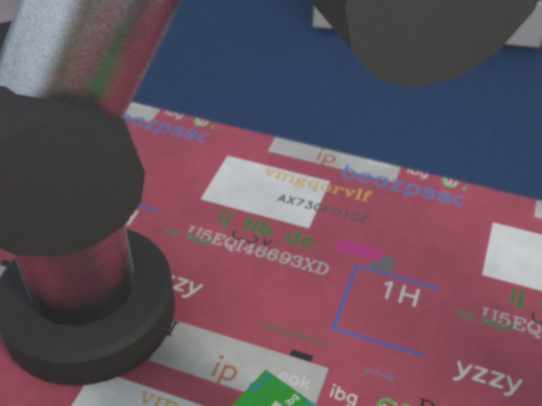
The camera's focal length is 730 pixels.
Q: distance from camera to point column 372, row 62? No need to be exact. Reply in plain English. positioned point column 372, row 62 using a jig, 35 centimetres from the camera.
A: According to the information above, 35 centimetres.
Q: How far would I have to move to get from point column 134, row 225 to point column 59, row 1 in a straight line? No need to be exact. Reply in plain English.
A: 34 centimetres
